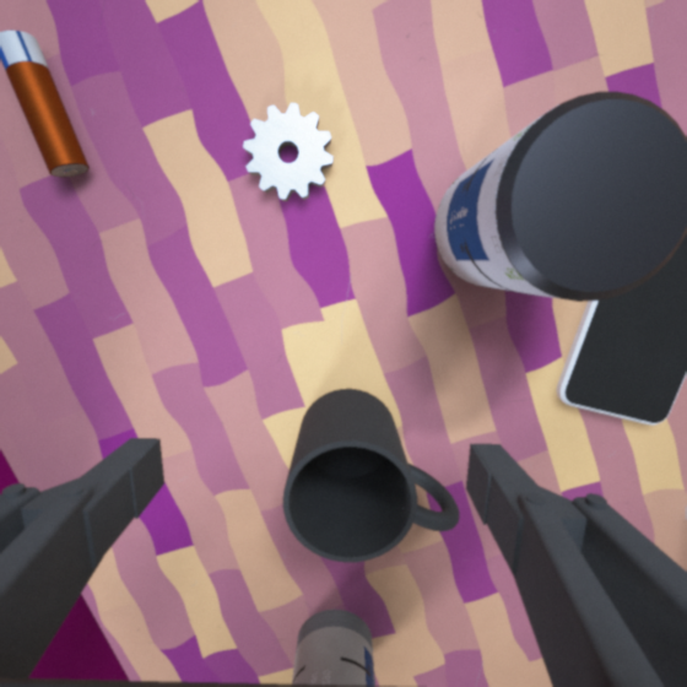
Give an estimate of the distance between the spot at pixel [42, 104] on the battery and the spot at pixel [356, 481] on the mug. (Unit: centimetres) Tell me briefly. Estimated: 29 centimeters.
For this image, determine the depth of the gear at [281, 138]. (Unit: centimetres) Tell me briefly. Roughly 23.3 centimeters from the viewpoint.
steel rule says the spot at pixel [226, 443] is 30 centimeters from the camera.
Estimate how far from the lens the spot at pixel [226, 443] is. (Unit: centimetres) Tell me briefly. From what you told me, 30 centimeters.
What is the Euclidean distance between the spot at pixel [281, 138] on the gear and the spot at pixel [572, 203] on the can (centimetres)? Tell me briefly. It comes to 17.3 centimeters.
